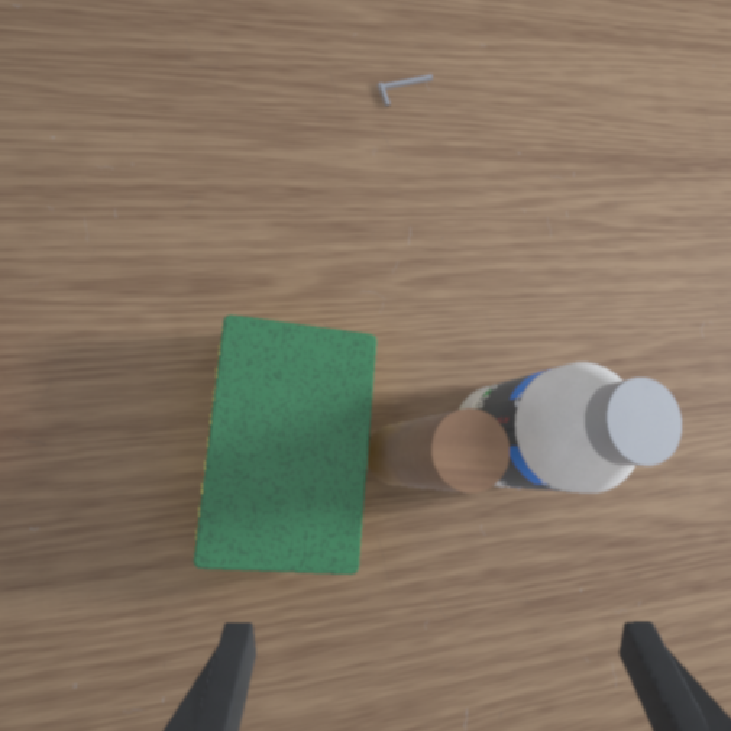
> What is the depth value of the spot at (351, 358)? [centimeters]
about 26.2 centimetres
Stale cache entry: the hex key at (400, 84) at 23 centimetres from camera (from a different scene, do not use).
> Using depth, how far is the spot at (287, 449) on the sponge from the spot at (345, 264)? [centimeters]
about 10.5 centimetres
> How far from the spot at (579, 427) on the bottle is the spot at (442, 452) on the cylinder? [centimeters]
about 5.2 centimetres
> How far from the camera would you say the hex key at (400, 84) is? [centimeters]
about 33 centimetres
